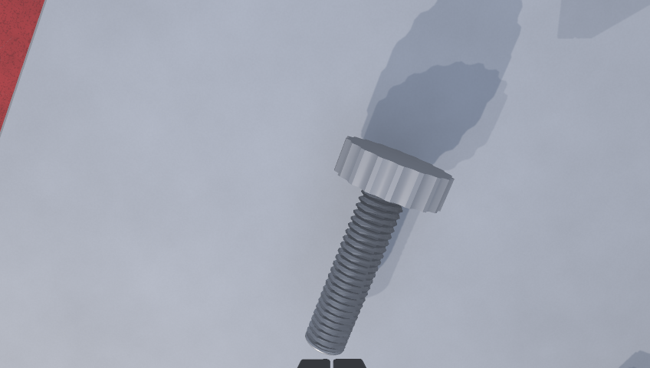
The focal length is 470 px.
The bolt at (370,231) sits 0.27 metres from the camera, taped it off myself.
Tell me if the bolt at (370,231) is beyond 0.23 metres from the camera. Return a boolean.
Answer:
True
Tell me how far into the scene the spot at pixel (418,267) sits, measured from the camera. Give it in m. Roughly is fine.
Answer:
0.32
